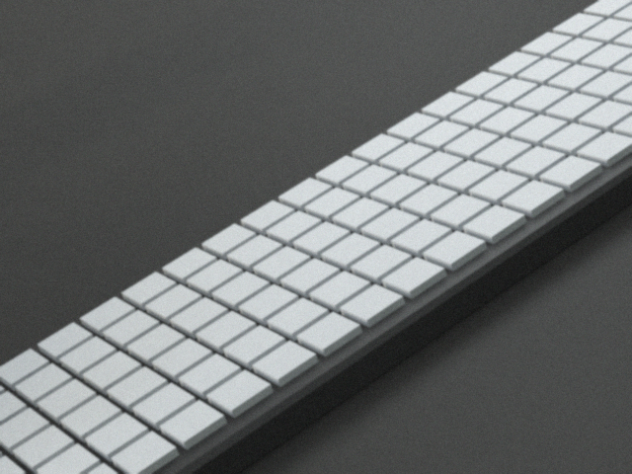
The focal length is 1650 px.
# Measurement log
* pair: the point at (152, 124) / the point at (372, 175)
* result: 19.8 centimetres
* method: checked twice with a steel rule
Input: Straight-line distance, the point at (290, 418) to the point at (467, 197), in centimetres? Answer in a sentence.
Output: I get 12.2 centimetres.
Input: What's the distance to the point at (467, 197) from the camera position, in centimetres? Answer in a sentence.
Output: That's 60.7 centimetres.
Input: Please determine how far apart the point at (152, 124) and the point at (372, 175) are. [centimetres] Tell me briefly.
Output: Straight line: 19.8 centimetres.
